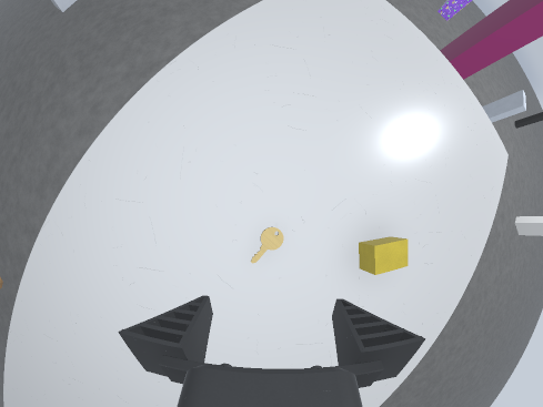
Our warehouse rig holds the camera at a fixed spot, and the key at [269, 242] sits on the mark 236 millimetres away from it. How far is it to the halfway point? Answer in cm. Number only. 11.8
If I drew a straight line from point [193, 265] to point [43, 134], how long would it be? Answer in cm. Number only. 141.6
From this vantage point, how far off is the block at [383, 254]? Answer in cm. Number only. 22.3
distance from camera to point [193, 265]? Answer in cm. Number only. 22.6
